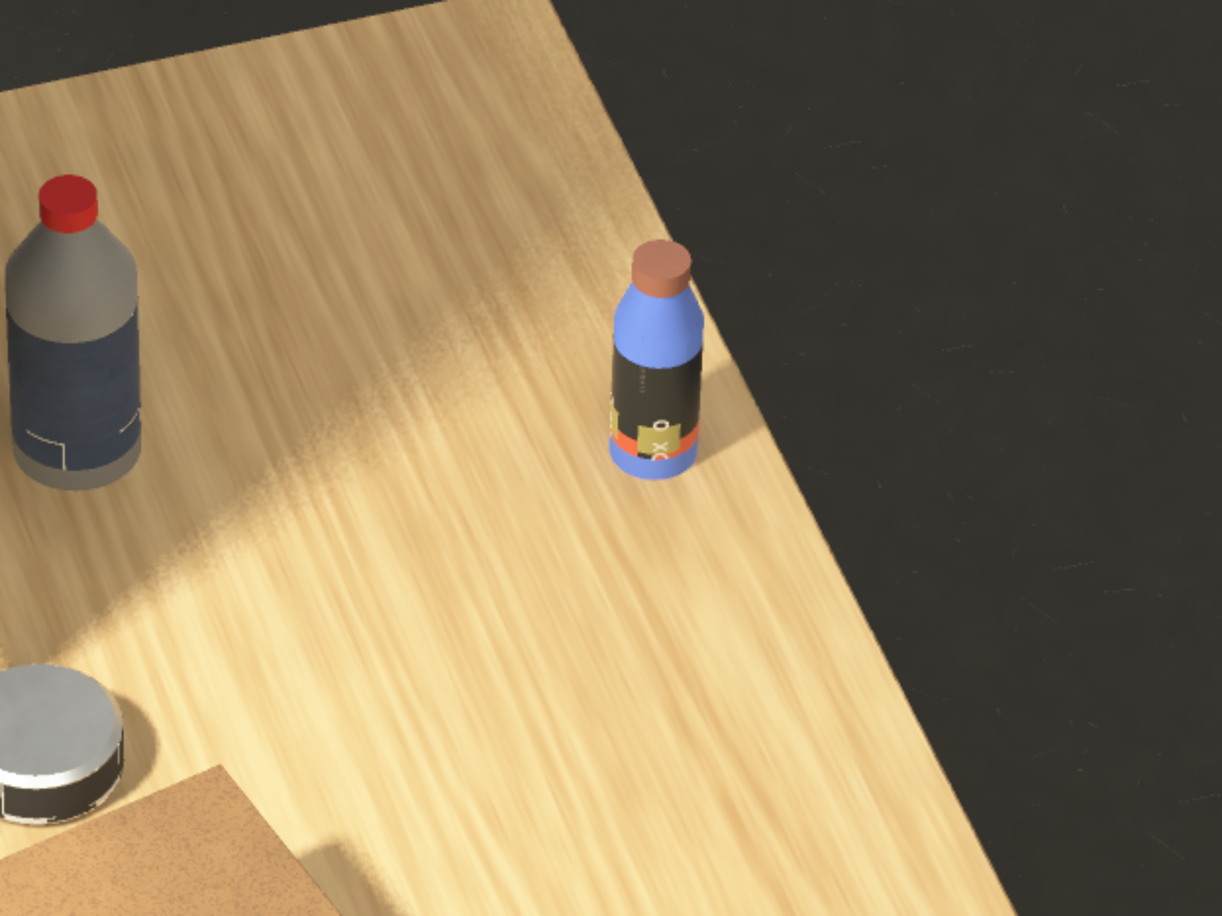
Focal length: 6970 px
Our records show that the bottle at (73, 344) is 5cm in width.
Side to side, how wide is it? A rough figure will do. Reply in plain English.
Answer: The physical width of the bottle at (73, 344) comes out to 5cm.
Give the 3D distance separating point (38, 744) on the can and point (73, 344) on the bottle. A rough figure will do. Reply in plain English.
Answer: The vector from point (38, 744) on the can to point (73, 344) on the bottle has a length of 17cm.
